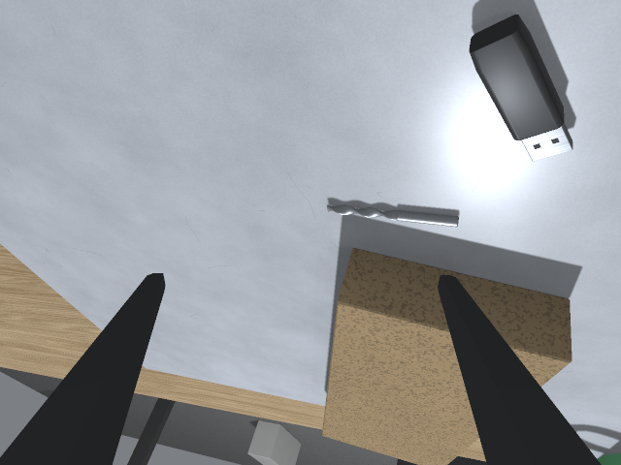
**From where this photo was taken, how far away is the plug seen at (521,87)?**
About 13.2 cm.

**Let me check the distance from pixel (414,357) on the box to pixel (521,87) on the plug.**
About 14.6 cm.

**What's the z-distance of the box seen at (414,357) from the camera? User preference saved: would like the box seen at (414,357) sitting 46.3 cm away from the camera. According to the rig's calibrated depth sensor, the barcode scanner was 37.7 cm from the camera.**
About 23.7 cm.

